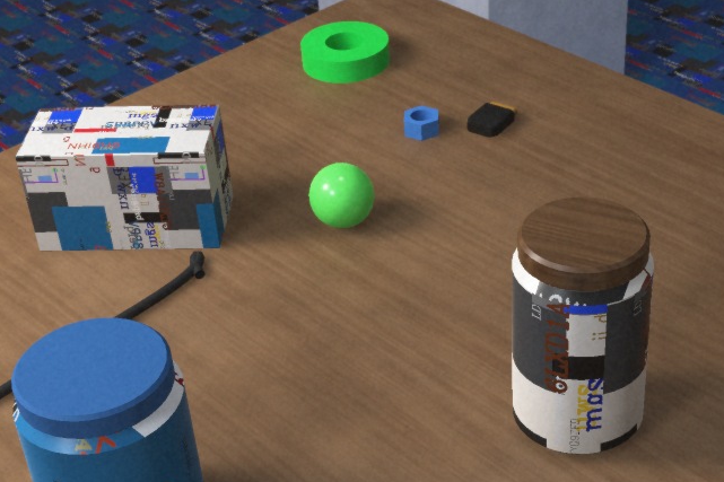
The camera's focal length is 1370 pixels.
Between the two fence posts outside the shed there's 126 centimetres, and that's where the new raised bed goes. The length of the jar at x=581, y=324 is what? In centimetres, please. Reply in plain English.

Roughly 13.8 centimetres.

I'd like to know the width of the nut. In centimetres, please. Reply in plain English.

Somewhere near 2.5 centimetres.

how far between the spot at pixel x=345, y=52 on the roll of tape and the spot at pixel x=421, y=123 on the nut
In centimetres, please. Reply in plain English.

Just about 12.5 centimetres.

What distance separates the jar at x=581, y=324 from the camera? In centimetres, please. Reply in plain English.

The depth is 69 centimetres.

